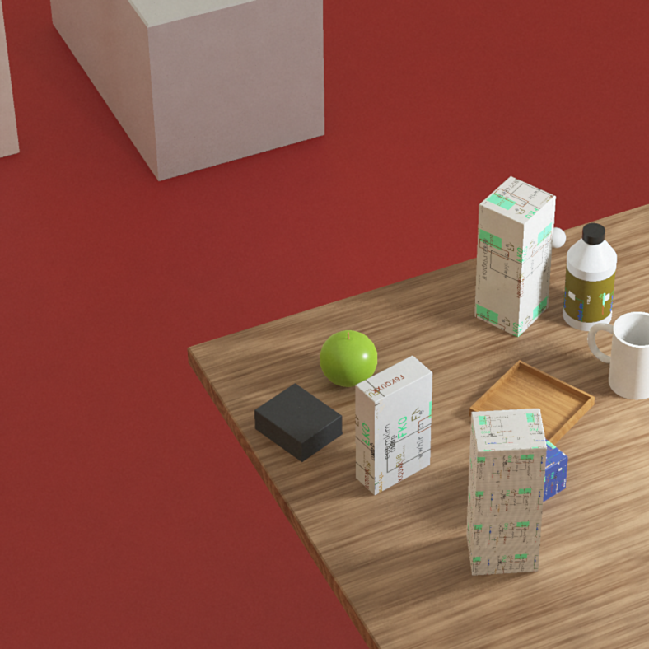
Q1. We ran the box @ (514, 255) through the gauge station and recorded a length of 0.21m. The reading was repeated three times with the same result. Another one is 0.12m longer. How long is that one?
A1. 0.33m

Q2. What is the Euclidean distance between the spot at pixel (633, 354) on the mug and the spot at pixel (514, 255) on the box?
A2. approximately 0.2m

